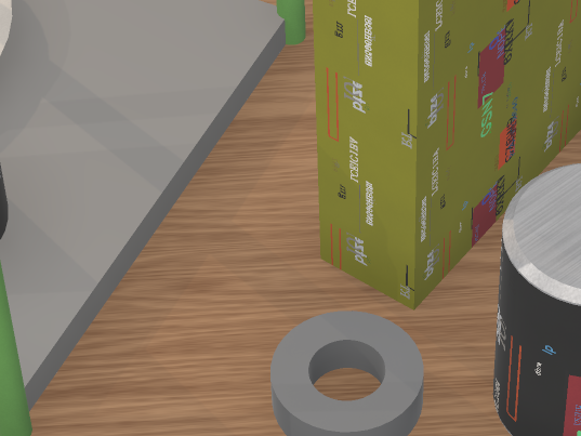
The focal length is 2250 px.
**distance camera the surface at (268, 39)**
Approximately 107.1 cm

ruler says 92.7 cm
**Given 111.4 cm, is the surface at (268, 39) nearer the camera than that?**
Yes

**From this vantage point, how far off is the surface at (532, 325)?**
Approximately 74.9 cm

